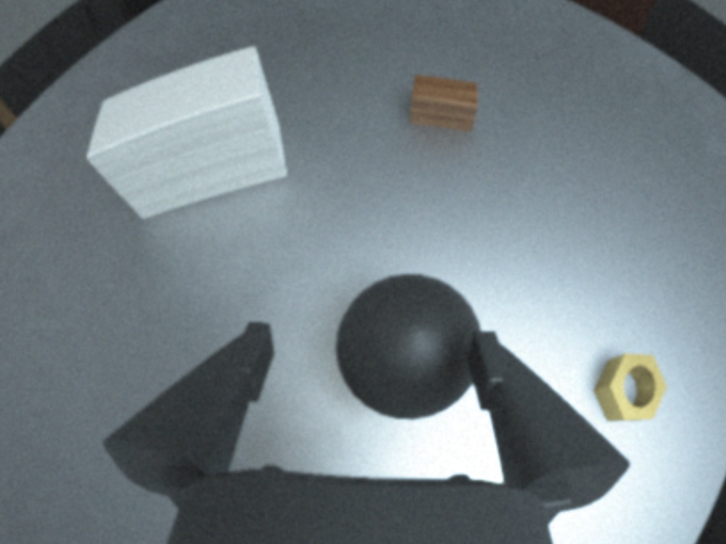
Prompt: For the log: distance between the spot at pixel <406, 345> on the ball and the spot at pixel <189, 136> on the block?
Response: roughly 17 centimeters

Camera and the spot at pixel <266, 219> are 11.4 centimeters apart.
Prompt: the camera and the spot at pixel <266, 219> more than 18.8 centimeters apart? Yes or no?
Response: no

